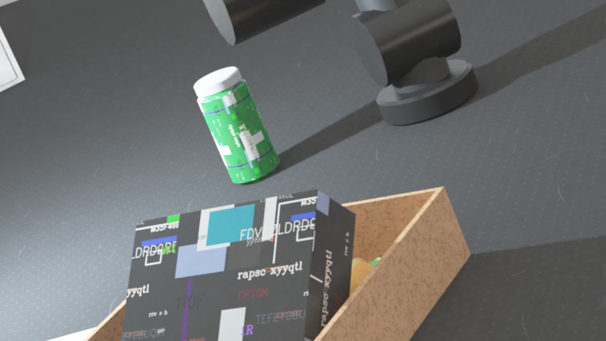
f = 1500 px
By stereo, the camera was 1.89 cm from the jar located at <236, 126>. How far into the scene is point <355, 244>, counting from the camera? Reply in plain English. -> The camera is 1.49 meters from point <355, 244>.
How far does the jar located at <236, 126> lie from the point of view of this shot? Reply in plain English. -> I think there's been a mix-up: it looks like 1.89 meters, not 1.89 cm.
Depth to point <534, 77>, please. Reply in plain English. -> Approximately 1.87 meters.
